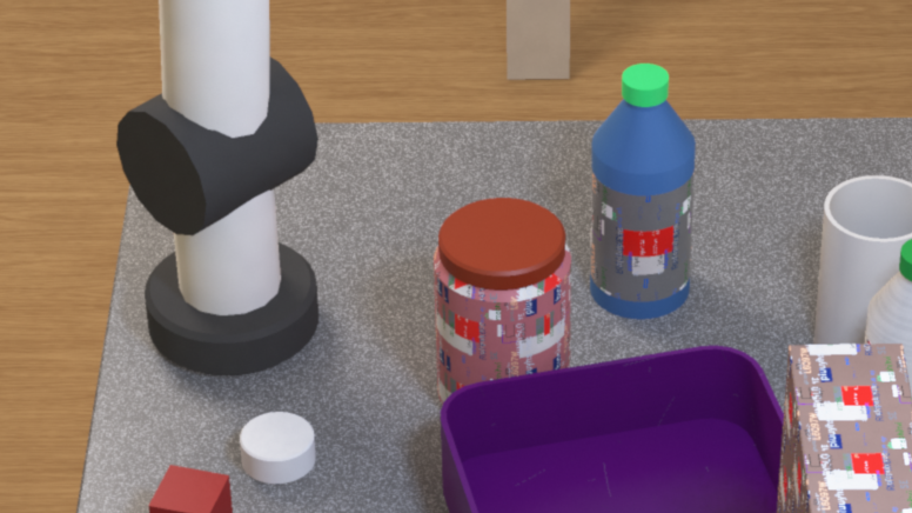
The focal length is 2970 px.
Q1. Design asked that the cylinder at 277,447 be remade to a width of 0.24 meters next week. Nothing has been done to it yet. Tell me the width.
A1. Edge to edge, the cylinder at 277,447 spans 0.05 meters.

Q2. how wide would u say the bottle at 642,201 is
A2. The width across the bottle at 642,201 works out to 0.07 meters.

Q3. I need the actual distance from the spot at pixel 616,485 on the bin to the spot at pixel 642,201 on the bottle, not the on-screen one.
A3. Straight-line distance, the spot at pixel 616,485 on the bin to the spot at pixel 642,201 on the bottle: 0.19 meters.

